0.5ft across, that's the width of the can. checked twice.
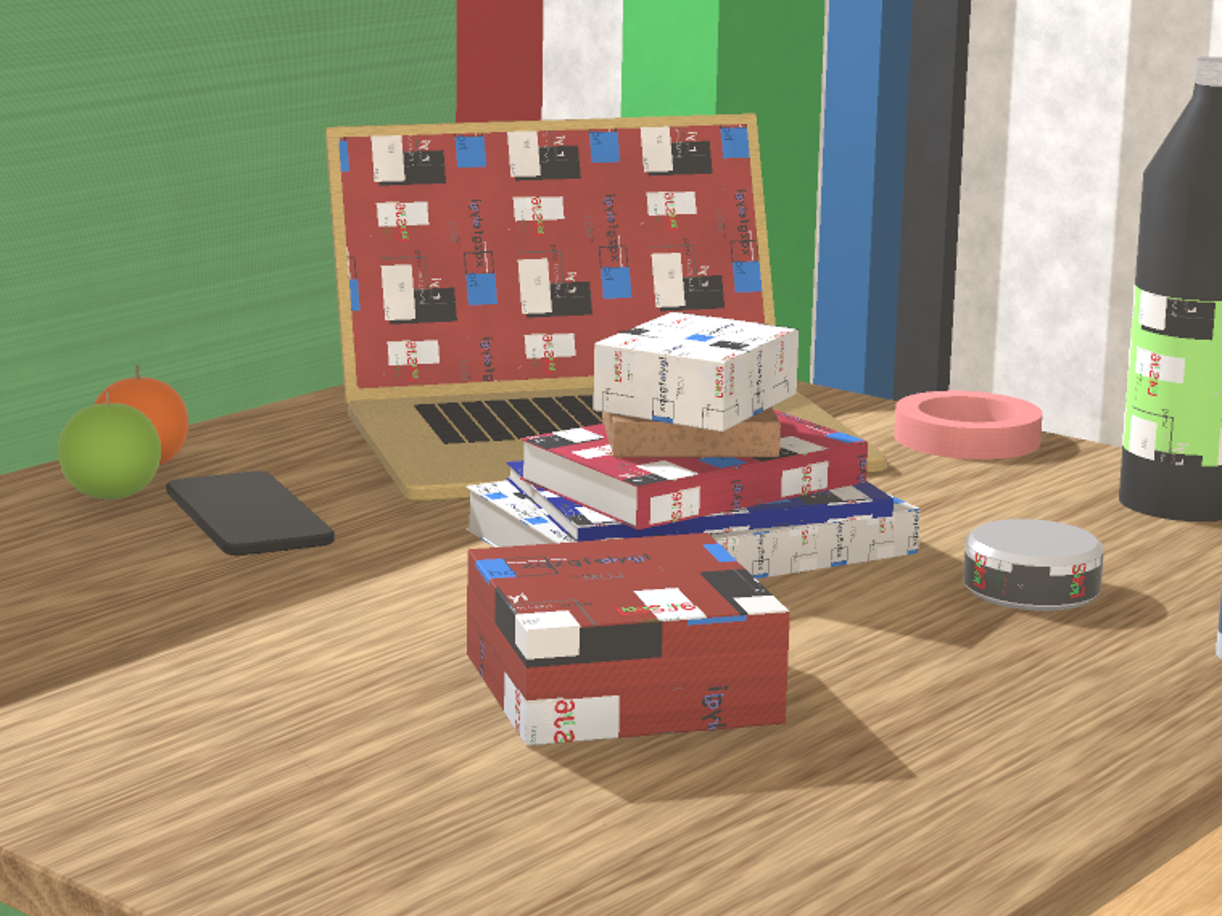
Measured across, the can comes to 0.5ft.
